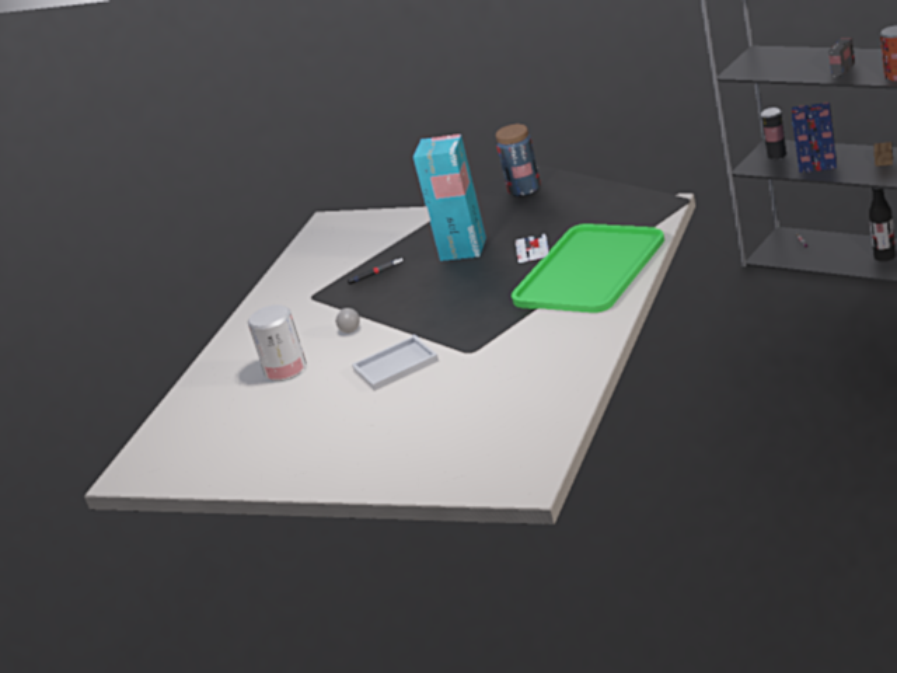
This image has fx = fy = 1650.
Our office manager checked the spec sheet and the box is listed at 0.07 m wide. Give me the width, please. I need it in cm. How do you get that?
Actual size ≈ 7.0 cm, as given
There's nothing to calculate: the width is 7.0 cm.
